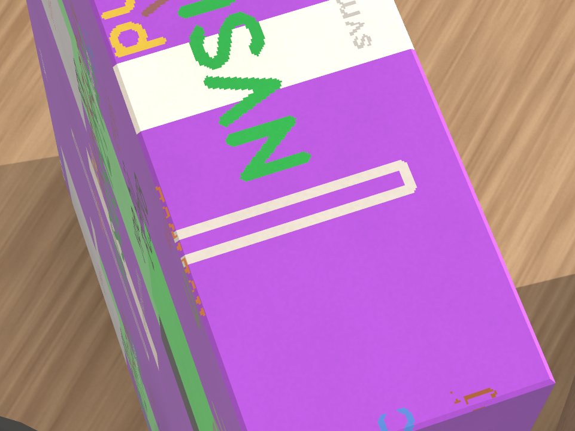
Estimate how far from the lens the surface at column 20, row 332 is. about 632 mm
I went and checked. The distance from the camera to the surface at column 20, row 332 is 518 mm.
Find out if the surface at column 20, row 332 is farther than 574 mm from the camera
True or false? false
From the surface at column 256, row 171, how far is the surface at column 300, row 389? about 33 mm
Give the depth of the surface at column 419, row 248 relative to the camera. about 261 mm
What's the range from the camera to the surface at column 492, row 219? about 535 mm
